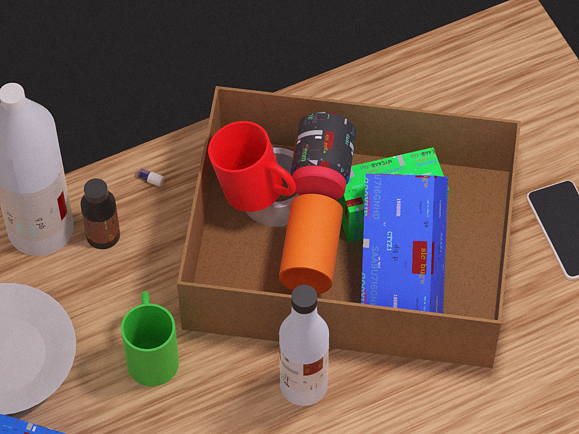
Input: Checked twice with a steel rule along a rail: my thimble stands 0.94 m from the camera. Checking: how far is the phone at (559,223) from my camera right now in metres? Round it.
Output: 2.6
